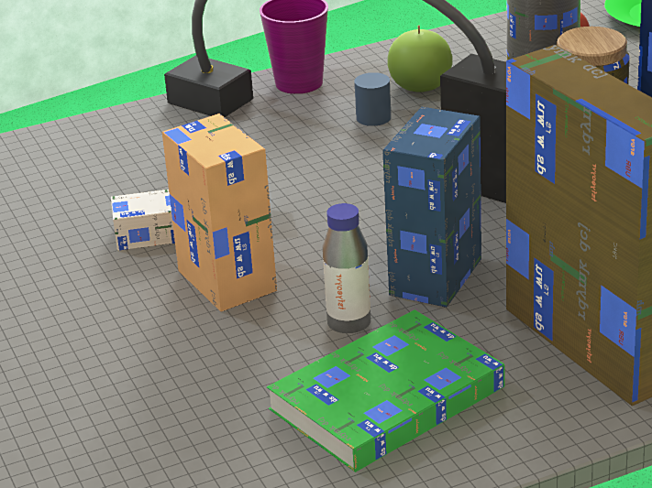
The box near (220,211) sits 1.62 m from the camera.
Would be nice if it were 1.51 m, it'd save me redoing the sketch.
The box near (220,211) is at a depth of 1.62 m.
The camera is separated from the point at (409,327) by 1.59 m.
